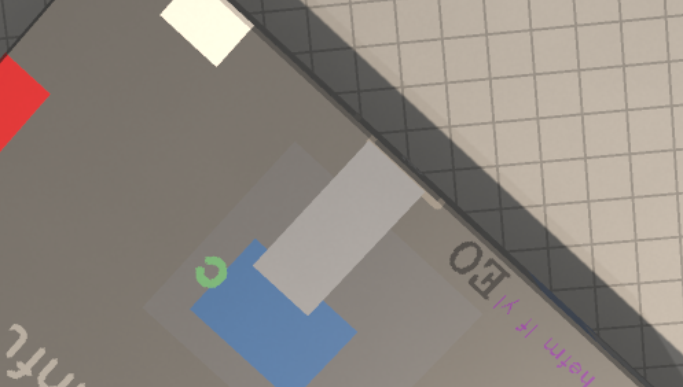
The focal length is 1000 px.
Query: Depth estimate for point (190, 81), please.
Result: 174 mm
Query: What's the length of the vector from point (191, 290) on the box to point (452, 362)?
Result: 48 mm
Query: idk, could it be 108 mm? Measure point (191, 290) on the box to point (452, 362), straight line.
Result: 48 mm
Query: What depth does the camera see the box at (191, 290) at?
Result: 178 mm
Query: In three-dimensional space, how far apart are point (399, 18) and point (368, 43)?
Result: 8 mm
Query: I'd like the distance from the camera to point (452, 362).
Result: 177 mm
